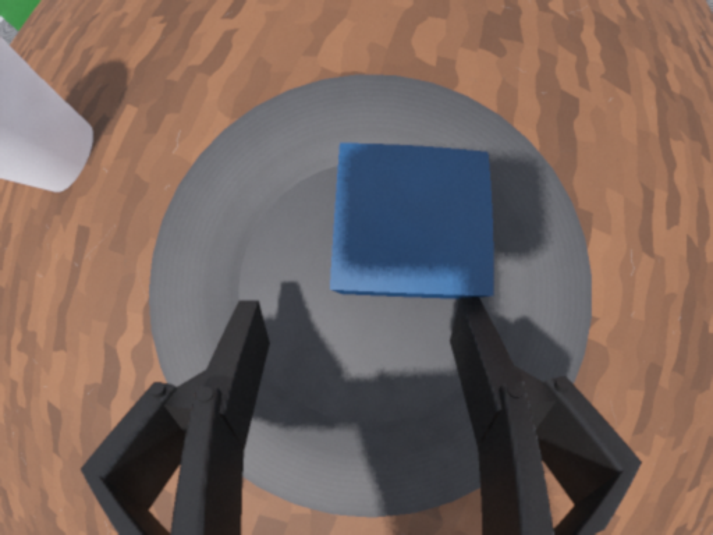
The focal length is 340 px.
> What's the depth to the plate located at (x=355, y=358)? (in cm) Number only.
14
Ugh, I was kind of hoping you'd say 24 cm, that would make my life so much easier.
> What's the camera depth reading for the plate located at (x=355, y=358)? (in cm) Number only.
14
